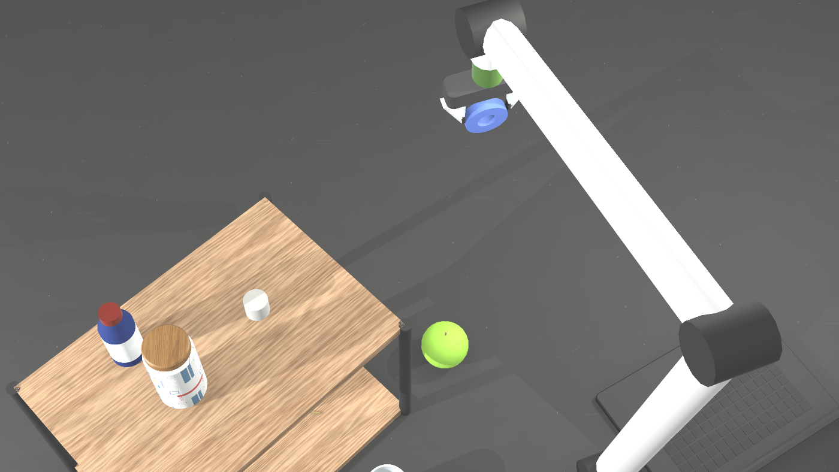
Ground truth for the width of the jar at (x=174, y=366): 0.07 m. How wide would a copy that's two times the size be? 0.14 m
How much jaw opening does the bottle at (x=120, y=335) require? Approximately 0.05 m
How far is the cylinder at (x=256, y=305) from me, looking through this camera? Approximately 1.64 m
